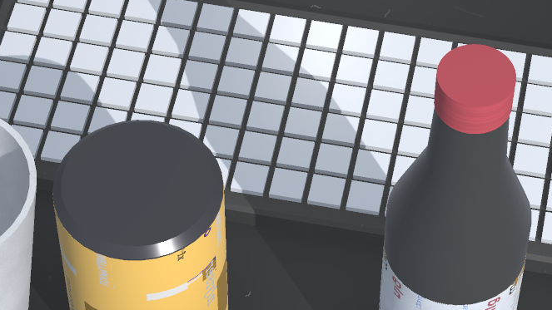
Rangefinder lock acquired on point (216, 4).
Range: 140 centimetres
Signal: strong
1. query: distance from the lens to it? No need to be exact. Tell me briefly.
Depth: 140 centimetres.
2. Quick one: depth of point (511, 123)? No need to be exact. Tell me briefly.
134 centimetres.
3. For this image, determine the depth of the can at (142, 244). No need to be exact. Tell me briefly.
114 centimetres from the camera.
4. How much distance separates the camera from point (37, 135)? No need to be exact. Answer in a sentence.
The camera is 133 centimetres from point (37, 135).
